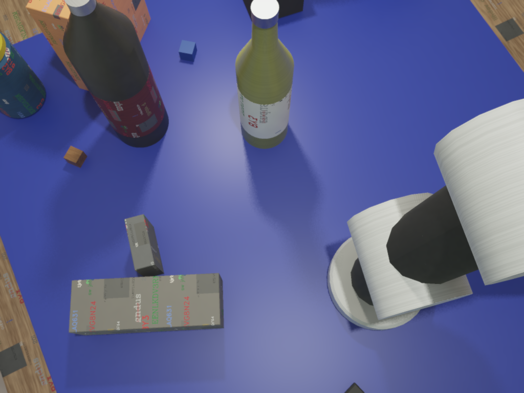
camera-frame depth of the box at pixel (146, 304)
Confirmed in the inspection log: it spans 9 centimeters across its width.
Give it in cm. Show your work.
Actual size: about 9.0 cm (given)
Edge pixels: (144, 277), (146, 331)
Size in pixels = sqrt((146 - 144)^2 + (331 - 277)^2) = 54 px
Focal length: about 520 px
Depth = focal length * actual size / size in pixels = 520 * 9.0 / 54 = 86.7 cm
